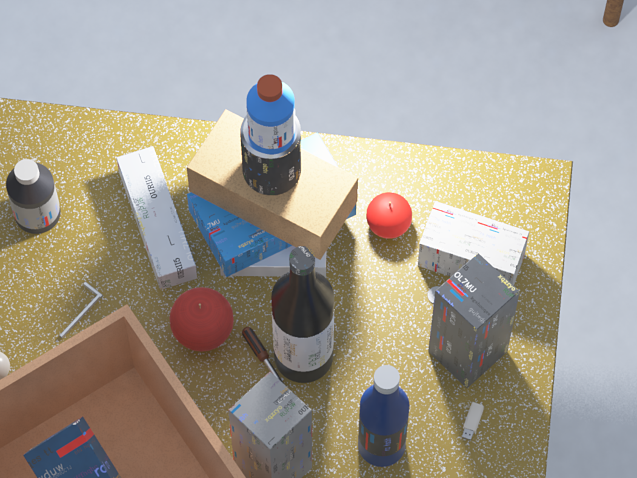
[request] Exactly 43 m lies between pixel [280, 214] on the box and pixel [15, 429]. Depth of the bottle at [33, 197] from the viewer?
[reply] 288 centimetres.
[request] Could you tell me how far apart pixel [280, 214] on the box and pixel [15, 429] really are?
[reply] That 43 m doesn't fit this picture. I'd estimate 43 centimetres.
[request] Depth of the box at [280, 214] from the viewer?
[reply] 281 centimetres.
